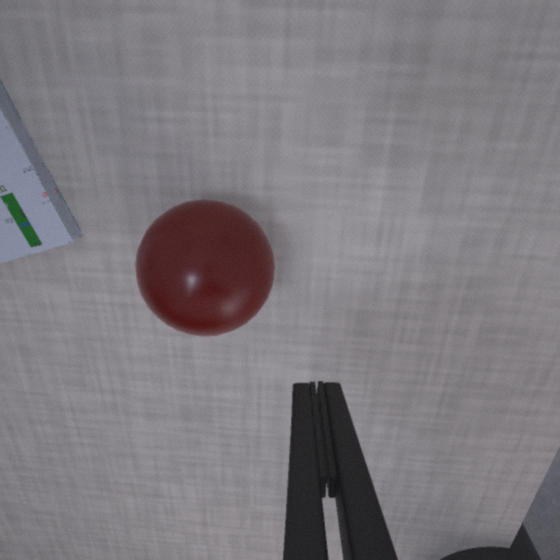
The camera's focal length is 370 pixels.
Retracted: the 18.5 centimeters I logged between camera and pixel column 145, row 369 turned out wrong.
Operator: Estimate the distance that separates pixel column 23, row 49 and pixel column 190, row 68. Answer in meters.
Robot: Going straight from pixel column 23, row 49 to pixel column 190, row 68 covers 0.069 m.
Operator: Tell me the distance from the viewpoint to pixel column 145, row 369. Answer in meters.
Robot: Pixel column 145, row 369 sits 0.219 m from the camera.
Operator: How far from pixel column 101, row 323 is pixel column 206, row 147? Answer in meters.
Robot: Measured in 3D, the distance from pixel column 206, row 147 to pixel column 101, row 323 is 0.115 m.
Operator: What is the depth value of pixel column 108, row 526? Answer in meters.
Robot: The z-distance from the camera to pixel column 108, row 526 is 0.288 m.
